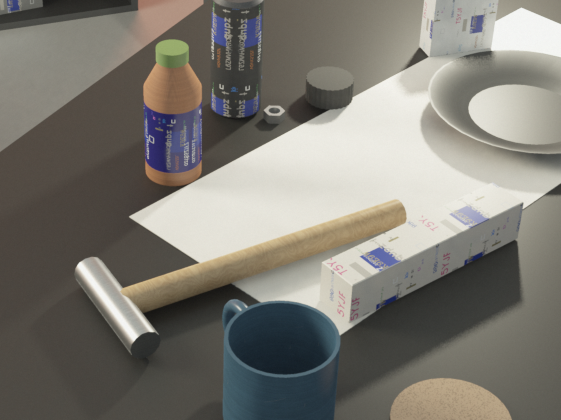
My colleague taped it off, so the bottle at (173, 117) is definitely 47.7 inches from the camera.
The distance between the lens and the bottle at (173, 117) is 47.7 inches.
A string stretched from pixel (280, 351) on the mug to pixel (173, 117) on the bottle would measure 11 inches.
